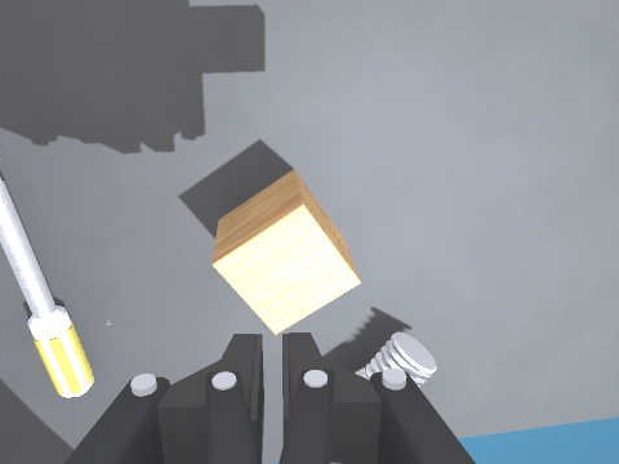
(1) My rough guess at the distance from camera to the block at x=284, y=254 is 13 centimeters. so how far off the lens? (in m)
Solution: 0.175 m.
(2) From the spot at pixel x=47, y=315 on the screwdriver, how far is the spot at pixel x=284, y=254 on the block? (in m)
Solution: 0.115 m.
